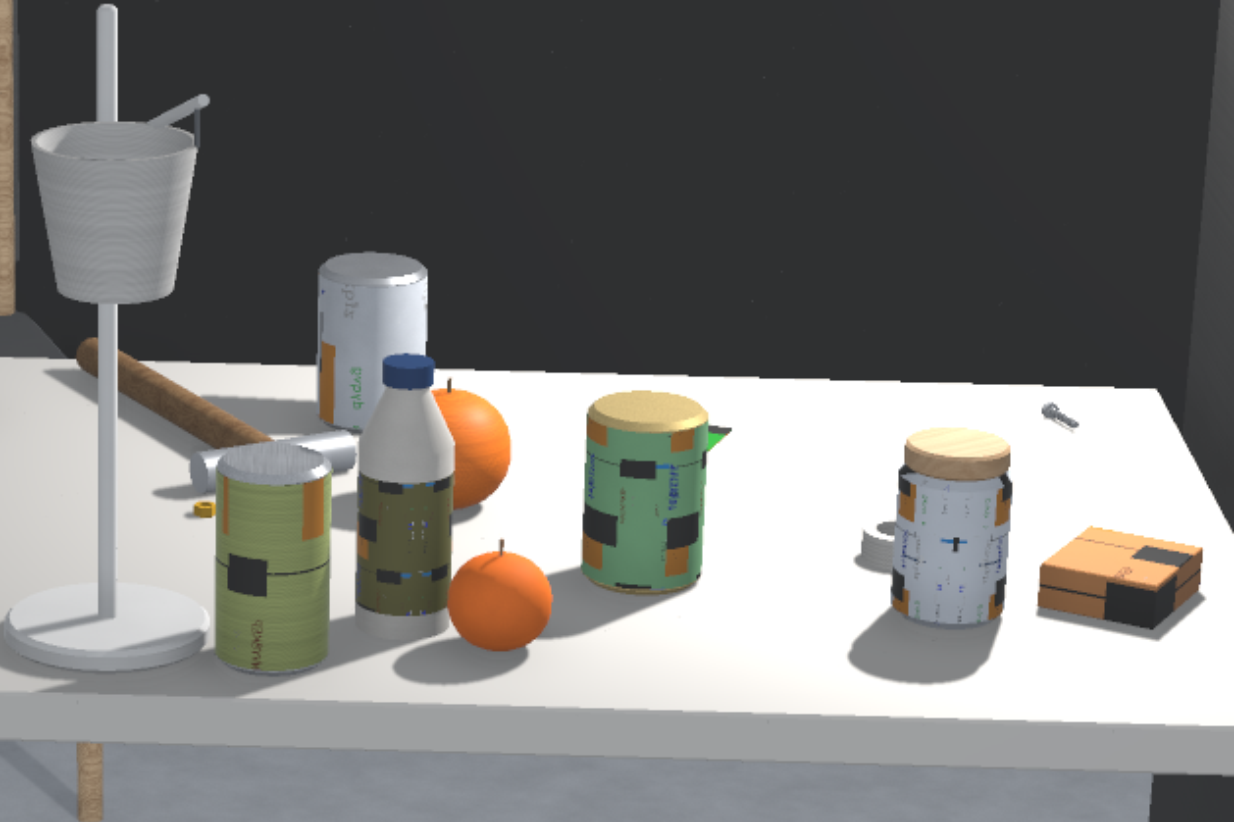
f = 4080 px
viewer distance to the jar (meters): 2.41
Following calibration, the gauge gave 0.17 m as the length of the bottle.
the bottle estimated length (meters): 0.17
